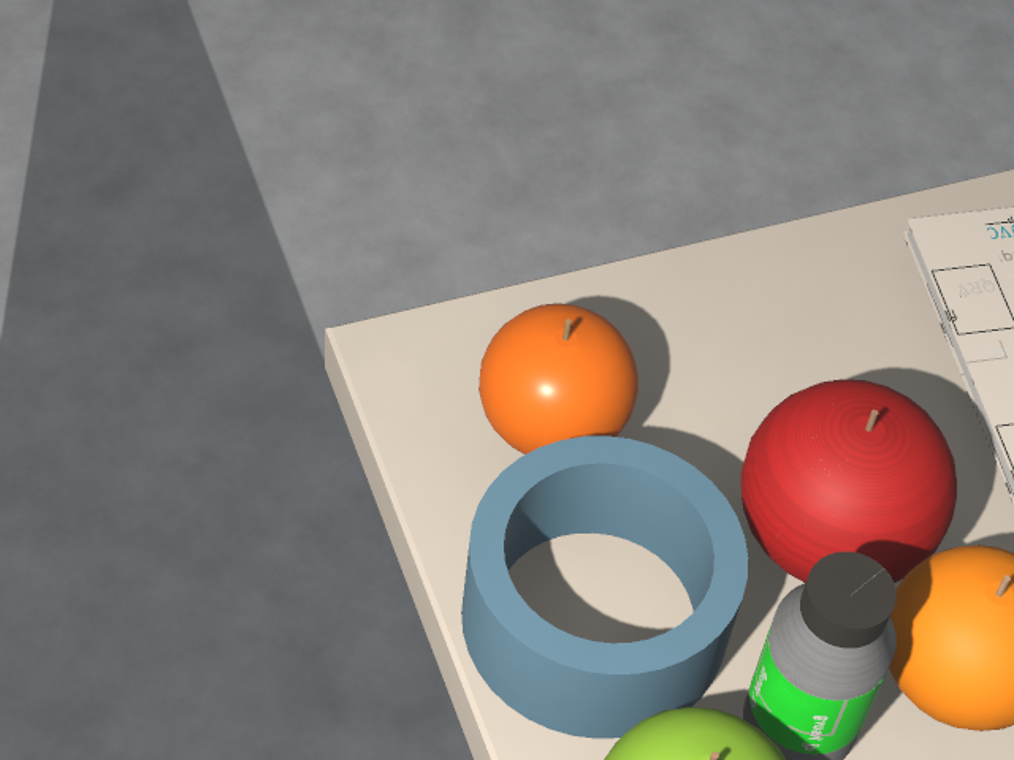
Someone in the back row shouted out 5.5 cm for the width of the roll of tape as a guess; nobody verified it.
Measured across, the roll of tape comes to 9.8 cm.
